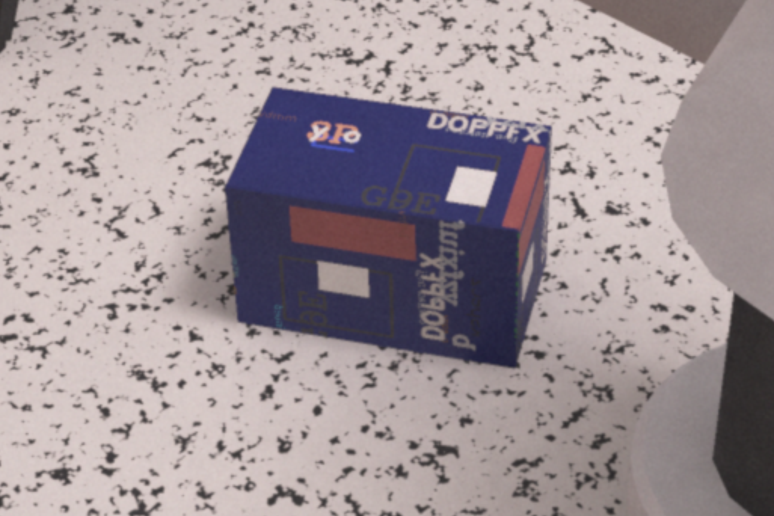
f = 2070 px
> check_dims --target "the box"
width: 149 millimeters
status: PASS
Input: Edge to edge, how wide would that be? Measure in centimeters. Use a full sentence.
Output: The box has a width of 14.9 cm.
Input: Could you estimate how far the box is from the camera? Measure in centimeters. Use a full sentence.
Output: The range from the camera to the box is 86.8 cm.
